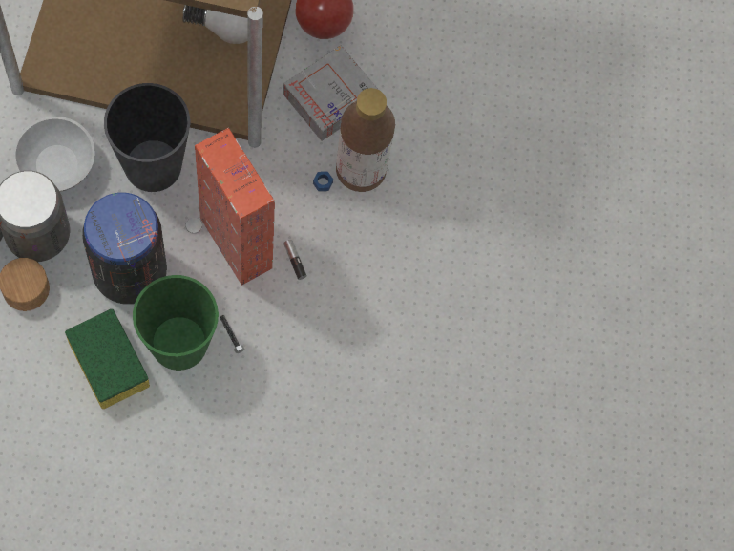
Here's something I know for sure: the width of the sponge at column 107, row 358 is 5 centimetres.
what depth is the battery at 156 centimetres.
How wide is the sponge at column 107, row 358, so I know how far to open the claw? 5 centimetres.
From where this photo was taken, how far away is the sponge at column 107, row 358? 151 centimetres.
